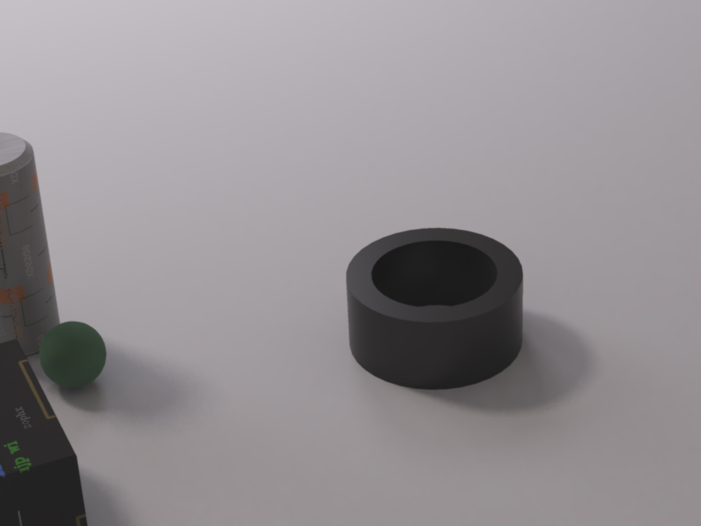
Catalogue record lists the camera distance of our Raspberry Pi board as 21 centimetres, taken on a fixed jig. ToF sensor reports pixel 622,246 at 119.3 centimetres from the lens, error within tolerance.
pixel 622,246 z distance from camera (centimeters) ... 119.3
